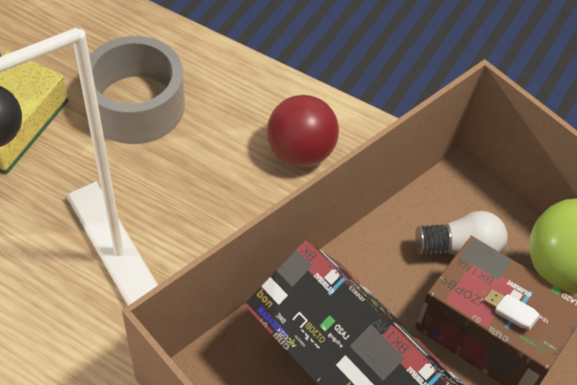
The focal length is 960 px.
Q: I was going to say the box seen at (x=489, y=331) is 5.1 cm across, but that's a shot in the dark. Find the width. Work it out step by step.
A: Distance ≈ 74.1 cm
Endpoints: (439, 276), (559, 354)
Span in the image = √((559 − 439)² + (354 − 276)²) = 143 px
Actual span = distance × span in the image ÷ focal length = 74.1 × 143 ÷ 960 = 11.0 cm
